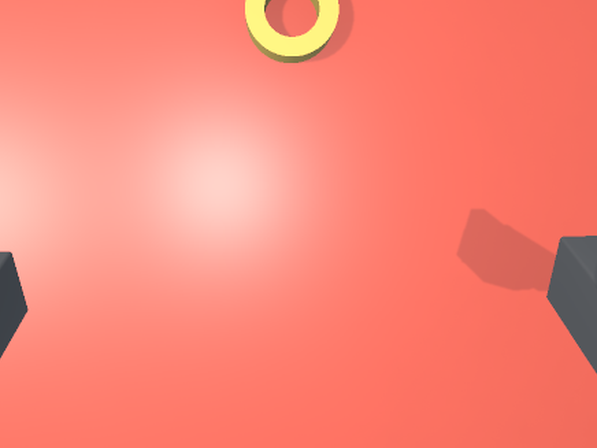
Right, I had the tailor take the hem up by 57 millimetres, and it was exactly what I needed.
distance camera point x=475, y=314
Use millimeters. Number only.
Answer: 391
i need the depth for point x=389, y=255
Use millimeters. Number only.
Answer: 387
